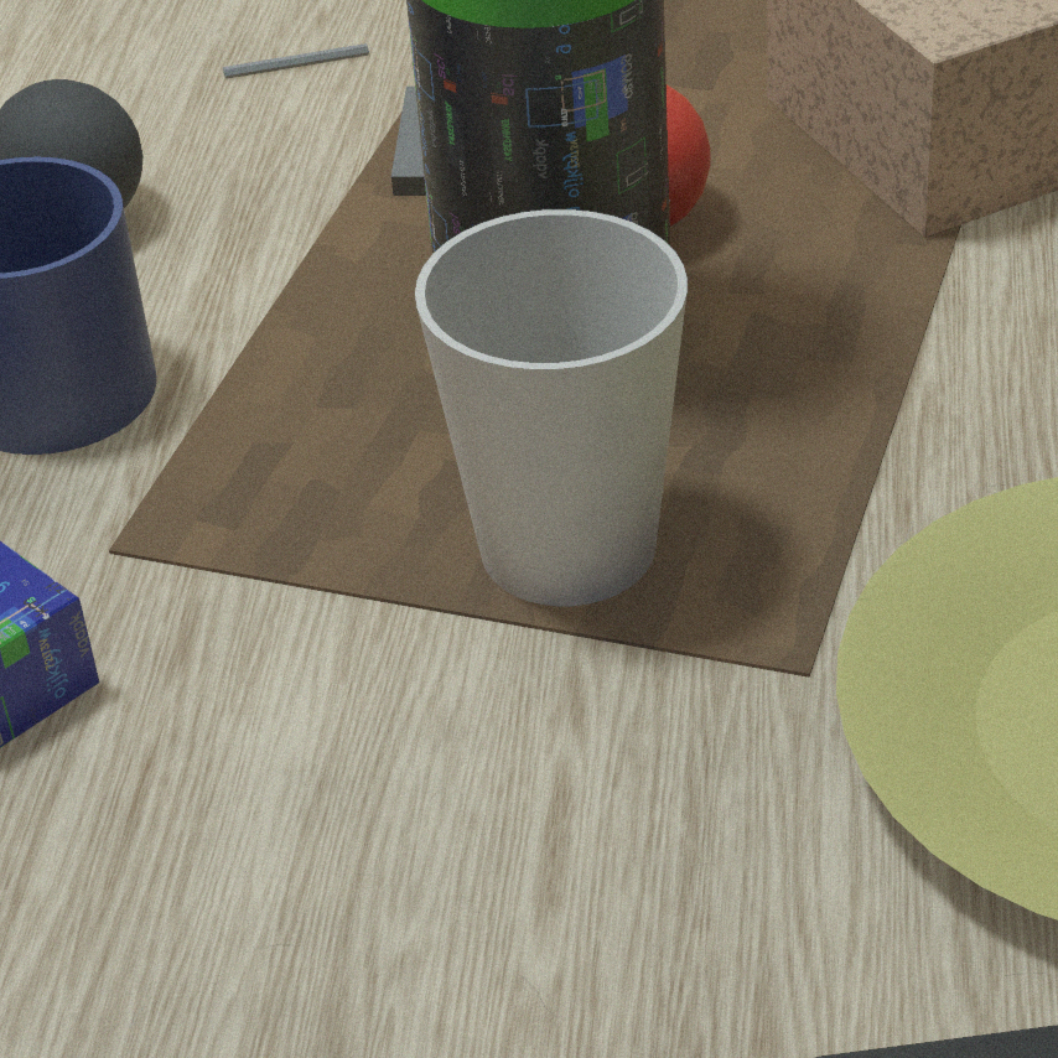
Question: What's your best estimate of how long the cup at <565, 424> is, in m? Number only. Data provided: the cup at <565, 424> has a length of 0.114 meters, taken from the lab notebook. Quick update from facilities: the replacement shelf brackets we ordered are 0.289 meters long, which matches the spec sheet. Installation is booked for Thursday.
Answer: 0.114

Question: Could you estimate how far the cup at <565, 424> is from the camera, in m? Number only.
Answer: 0.693

